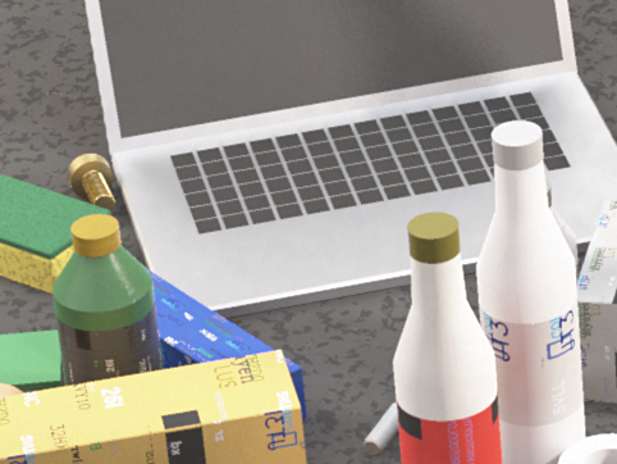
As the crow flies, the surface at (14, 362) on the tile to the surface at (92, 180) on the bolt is 0.21 m.
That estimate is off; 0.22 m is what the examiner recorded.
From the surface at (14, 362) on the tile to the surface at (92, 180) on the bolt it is 0.22 m.
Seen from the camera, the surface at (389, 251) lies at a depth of 3.02 m.
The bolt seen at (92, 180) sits 3.12 m from the camera.
